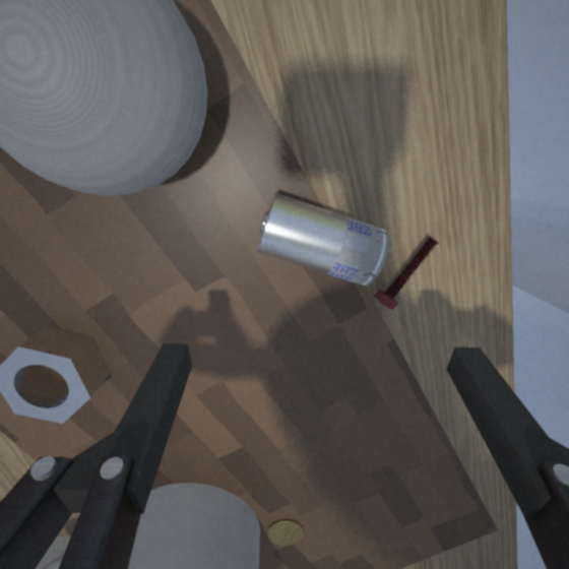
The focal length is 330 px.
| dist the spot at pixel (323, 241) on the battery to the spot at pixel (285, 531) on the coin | 0.204 metres. |
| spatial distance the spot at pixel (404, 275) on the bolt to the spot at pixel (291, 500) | 0.164 metres. |
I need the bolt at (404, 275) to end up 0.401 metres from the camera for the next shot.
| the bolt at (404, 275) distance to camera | 0.156 metres. |
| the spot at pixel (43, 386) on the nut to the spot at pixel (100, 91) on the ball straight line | 0.155 metres. |
